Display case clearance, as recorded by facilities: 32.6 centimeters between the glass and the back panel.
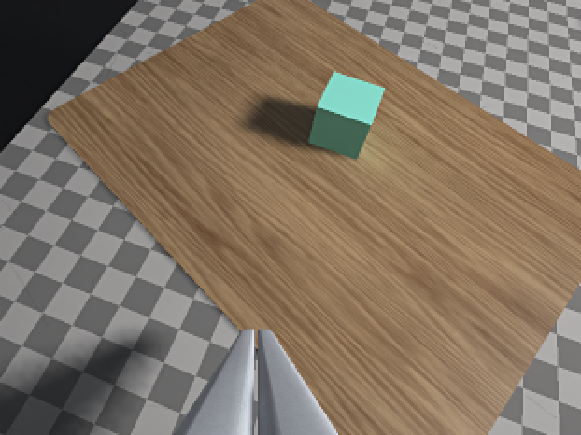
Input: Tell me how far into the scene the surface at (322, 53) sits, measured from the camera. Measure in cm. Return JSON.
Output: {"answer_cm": 29.5}
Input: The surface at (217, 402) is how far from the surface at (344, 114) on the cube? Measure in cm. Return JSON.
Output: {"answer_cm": 16.1}
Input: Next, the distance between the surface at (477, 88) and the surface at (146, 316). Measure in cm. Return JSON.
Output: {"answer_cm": 26.5}
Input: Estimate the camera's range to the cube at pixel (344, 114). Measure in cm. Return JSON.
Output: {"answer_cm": 22.5}
